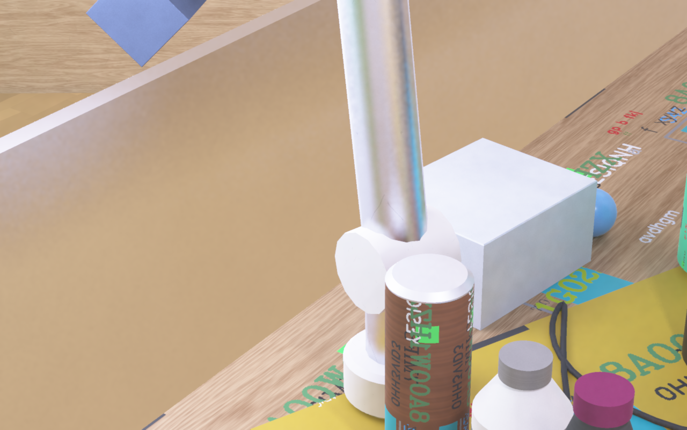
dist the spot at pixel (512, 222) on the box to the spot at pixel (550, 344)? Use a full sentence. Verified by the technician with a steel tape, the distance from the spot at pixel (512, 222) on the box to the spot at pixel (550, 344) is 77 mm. Between the spot at pixel (512, 222) on the box and the spot at pixel (550, 344), the distance is 77 mm.
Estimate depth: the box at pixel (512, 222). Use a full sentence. The distance from the camera to the box at pixel (512, 222) is 835 mm.
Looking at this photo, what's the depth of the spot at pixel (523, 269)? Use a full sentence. The depth of the spot at pixel (523, 269) is 852 mm.
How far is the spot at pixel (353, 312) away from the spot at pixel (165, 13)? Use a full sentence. From the spot at pixel (353, 312) to the spot at pixel (165, 13) it is 220 mm.
